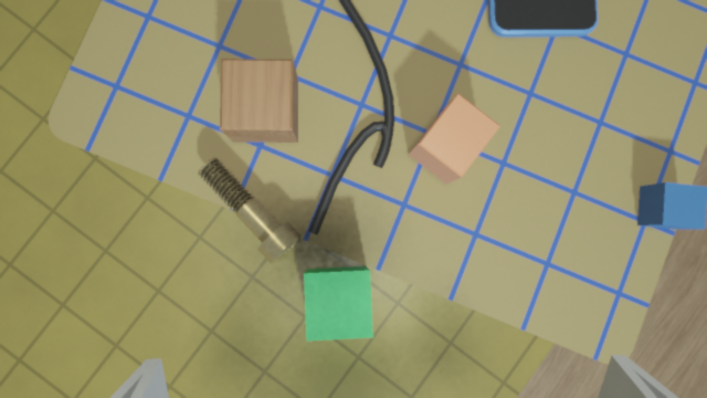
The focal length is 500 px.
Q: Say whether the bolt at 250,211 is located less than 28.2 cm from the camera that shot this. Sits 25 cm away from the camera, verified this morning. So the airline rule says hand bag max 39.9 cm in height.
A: yes
